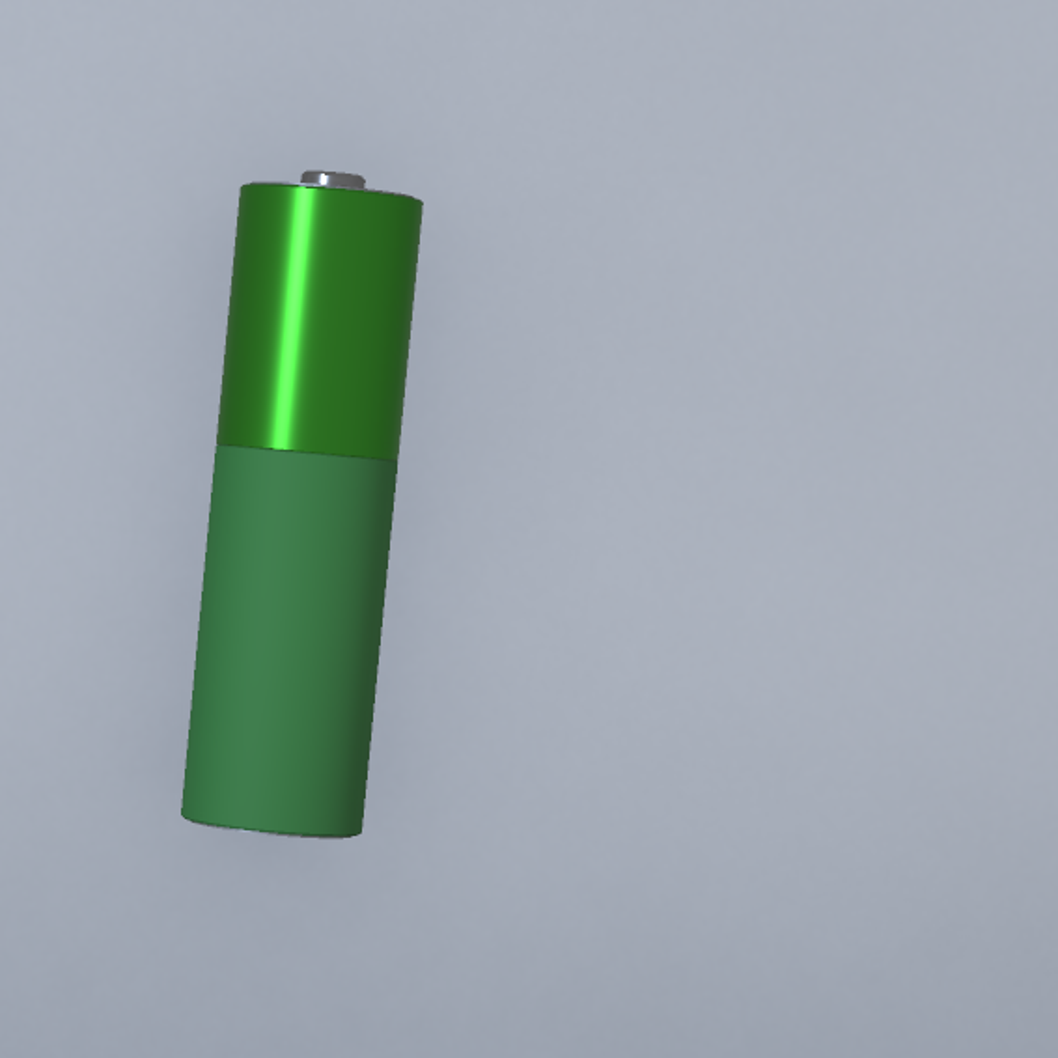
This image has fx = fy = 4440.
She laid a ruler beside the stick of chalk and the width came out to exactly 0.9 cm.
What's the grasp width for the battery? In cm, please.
about 1.4 cm
